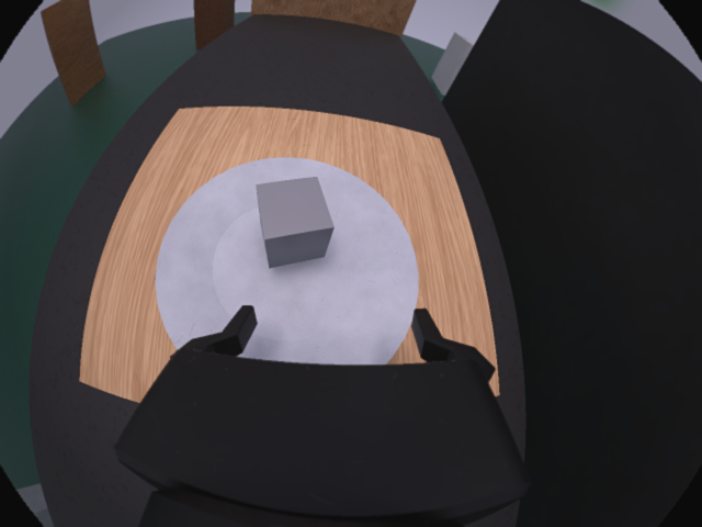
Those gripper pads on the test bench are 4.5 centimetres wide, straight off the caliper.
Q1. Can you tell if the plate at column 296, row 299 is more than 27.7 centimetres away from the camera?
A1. nope

